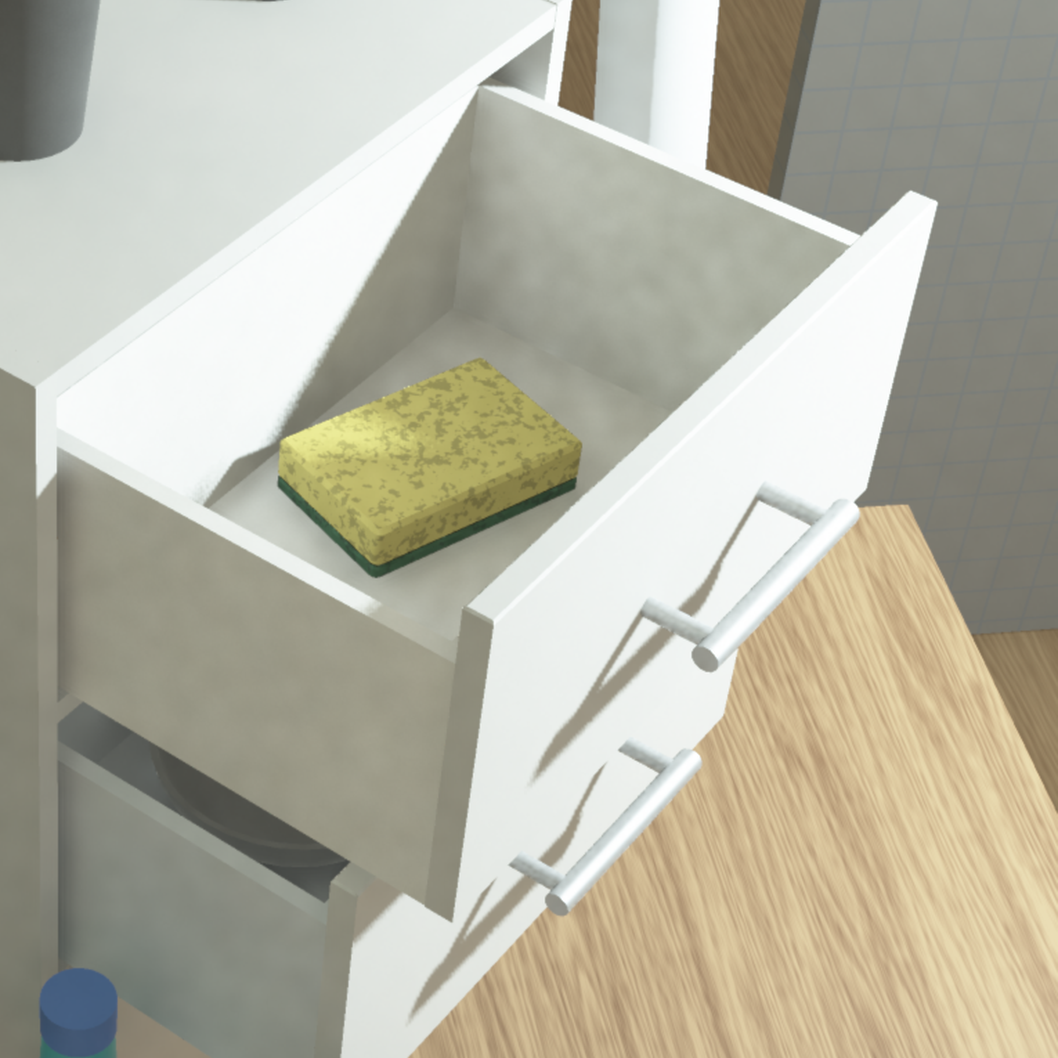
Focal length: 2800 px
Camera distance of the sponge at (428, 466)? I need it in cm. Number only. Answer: 112.3
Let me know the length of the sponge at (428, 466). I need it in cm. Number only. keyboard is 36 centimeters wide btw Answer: 10.9
